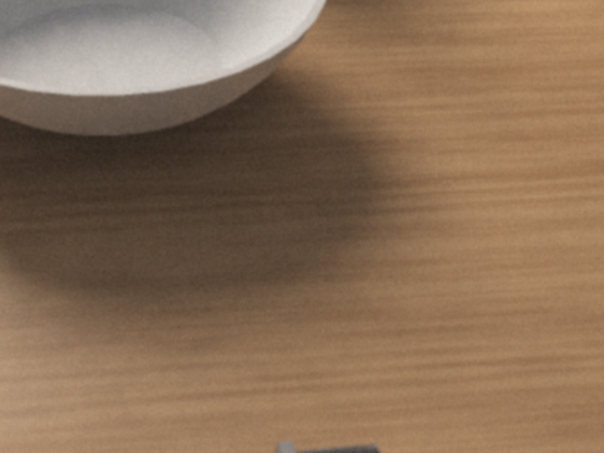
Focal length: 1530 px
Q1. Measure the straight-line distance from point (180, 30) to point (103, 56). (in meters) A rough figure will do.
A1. 0.03 m

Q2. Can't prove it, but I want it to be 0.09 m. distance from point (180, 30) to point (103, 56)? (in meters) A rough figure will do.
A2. 0.03 m

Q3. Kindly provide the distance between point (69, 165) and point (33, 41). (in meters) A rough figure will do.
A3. 0.06 m

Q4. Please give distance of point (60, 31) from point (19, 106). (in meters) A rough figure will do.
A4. 0.08 m

